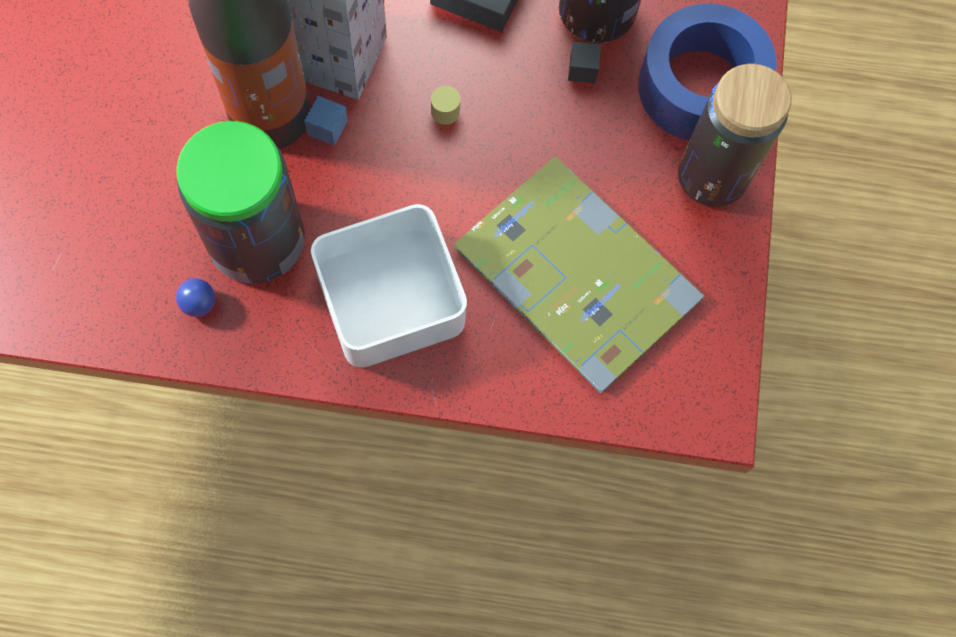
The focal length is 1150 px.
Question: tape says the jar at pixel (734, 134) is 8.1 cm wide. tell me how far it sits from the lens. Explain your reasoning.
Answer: Physical size = 8.1 cm (as stated)
Edge pixels: (700, 118), (768, 152)
Size in the image = sqrt((768 - 700)^2 + (152 - 118)^2) = 76 px
Distance from the camera = focal length * physical size / size in the image = 1150 * 8.1 / 76 = 122.6 cm
